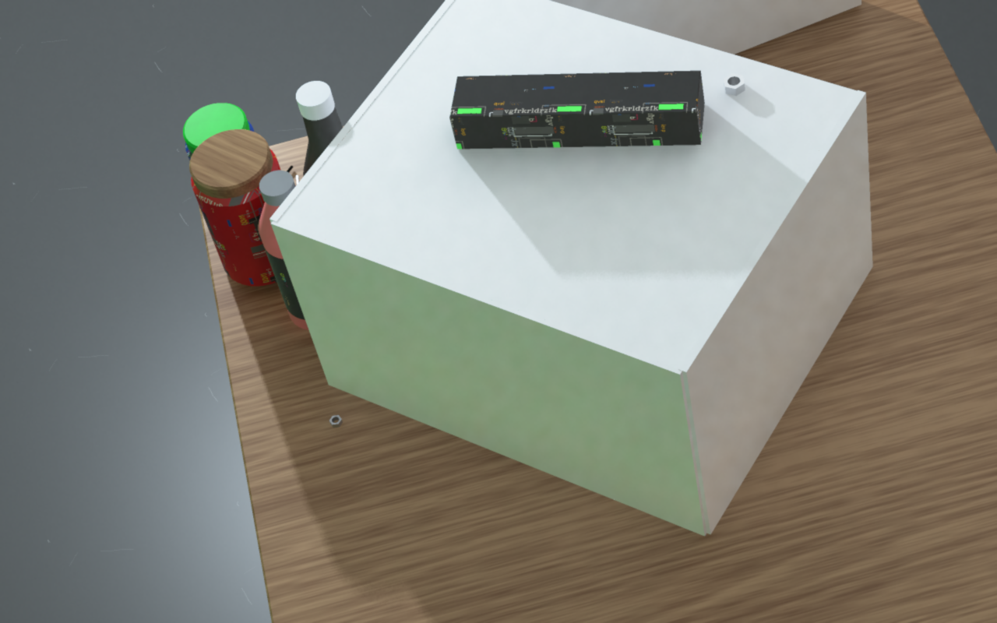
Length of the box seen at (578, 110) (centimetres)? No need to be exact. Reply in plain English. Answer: around 20 cm
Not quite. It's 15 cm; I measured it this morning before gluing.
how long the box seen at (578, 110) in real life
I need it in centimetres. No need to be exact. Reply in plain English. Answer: 15 cm.
